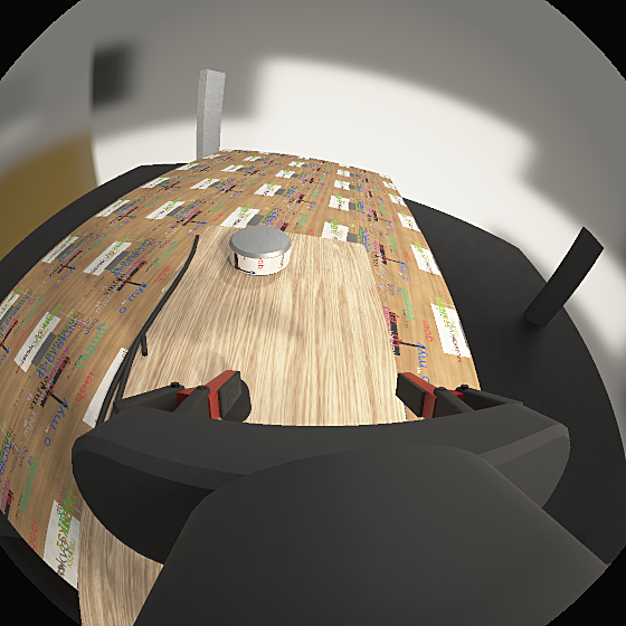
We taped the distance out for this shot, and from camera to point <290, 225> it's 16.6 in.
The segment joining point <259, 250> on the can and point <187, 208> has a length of 10.9 in.
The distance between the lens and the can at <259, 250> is 11.3 in.
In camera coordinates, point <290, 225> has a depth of 16.6 in.
